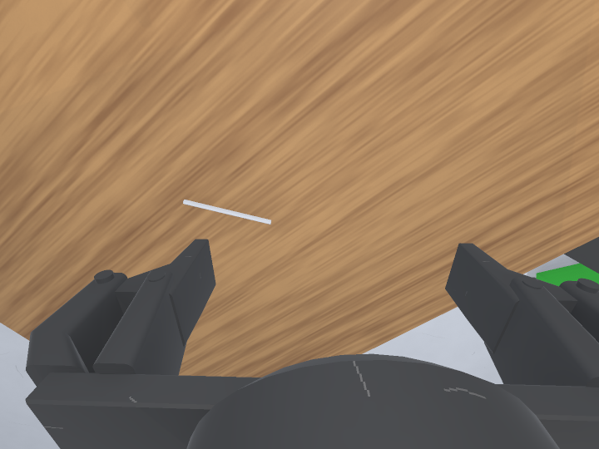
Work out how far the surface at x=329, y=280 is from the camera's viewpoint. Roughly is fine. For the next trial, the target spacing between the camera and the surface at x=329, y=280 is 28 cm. about 23 cm
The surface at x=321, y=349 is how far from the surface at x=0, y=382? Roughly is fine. about 35 cm
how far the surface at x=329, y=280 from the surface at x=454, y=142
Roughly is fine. about 14 cm
